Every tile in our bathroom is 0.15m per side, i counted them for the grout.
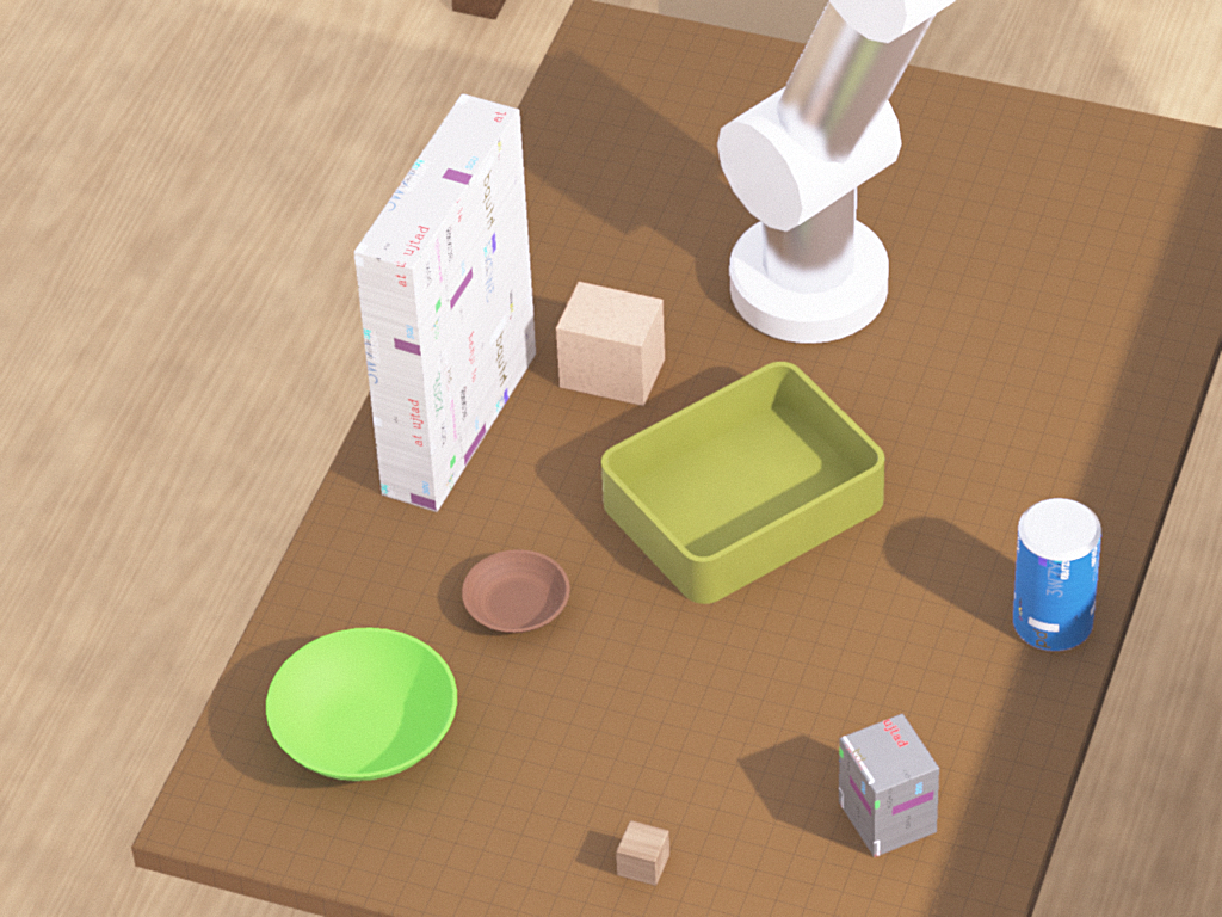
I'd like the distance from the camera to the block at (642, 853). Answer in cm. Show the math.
Physical size ≈ 3.7 cm
Edges: (620, 846), (666, 859)
Size in the image = √((666 - 620)² + (859 - 846)²) = 48 px
Focal length ≈ 4070 px
Distance from the camera = focal length · physical size / size in the image = 4070 · 3.7 / 48 = 313.7 cm
